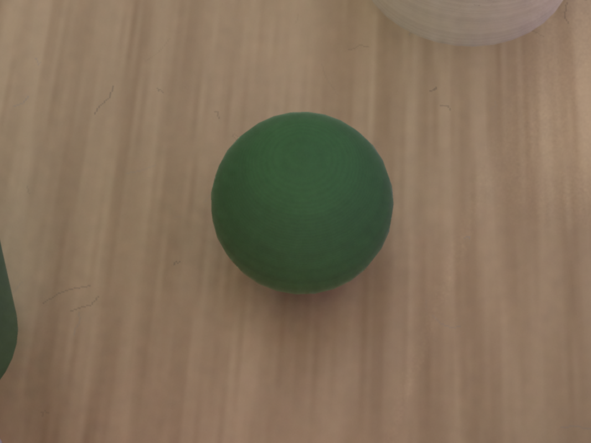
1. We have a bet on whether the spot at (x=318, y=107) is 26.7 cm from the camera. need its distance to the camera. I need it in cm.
About 38.4 centimeters.
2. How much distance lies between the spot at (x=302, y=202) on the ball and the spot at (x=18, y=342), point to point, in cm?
About 9 centimeters.
